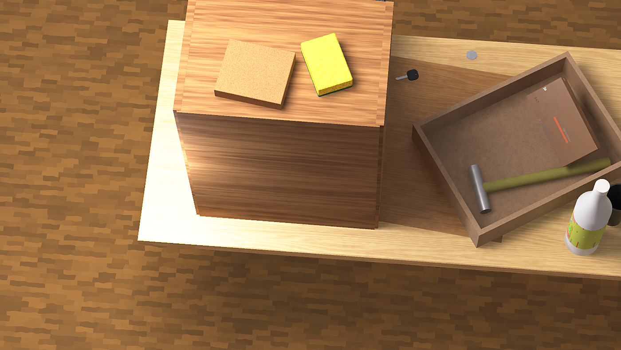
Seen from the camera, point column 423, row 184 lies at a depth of 3.49 meters.
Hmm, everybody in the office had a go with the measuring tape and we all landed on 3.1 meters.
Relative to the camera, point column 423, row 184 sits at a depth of 3.1 meters.
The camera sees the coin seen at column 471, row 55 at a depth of 3.21 meters.
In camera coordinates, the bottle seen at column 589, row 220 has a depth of 2.88 meters.
